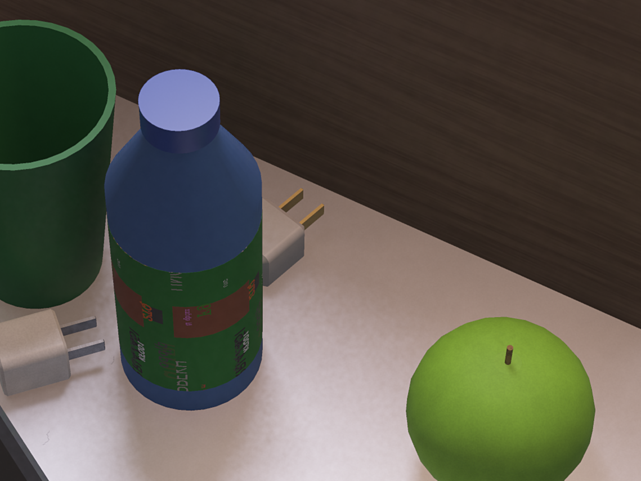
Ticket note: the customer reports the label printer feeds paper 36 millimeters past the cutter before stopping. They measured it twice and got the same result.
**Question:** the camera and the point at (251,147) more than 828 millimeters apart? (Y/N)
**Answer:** Y

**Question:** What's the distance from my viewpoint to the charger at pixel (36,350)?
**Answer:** 898 millimeters

